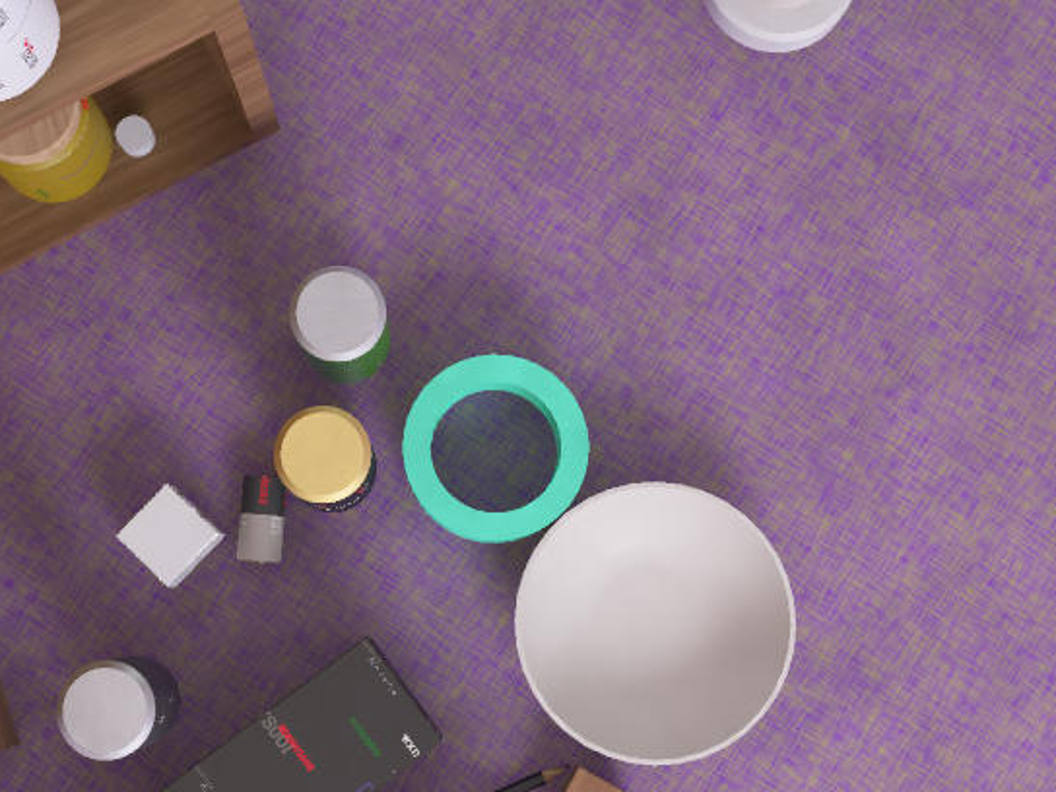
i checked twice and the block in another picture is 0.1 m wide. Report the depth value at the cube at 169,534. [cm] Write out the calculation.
True size ~ 4.5 cm
Edge pixels: (142, 507), (197, 562)
Size in pixels = sqrt((197 - 142)**2 + (562 - 507)**2) = 78 px
Focal length ~ 2340 px
Depth = focal length * true size / size in pixels = 2340 * 4.5 / 78 = 135.0 cm
